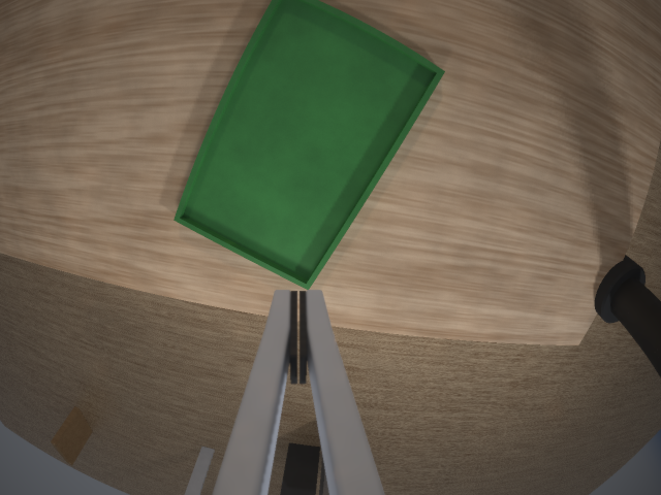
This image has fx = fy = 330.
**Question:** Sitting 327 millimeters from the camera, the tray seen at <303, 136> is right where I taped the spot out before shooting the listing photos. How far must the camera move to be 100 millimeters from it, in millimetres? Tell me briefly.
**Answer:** That comes to 227 millimeters.

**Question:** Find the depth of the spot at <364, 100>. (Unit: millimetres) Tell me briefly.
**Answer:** The range from the camera to the spot at <364, 100> is 309 millimeters.

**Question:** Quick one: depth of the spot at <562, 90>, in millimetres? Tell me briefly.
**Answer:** The distance between the lens and the spot at <562, 90> is 289 millimeters.

